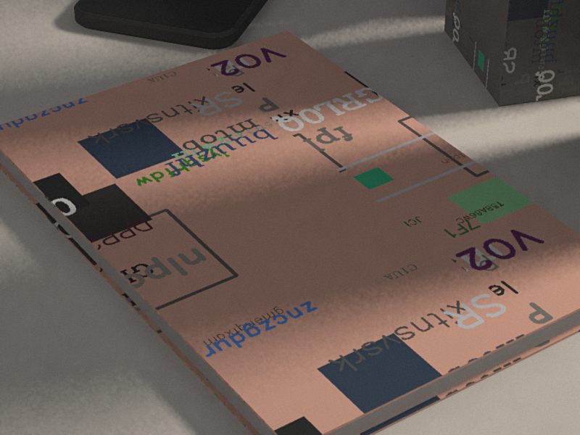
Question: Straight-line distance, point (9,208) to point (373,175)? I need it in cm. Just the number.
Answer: 13.5

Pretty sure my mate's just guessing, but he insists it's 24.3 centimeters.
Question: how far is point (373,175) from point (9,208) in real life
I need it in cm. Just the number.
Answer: 13.5

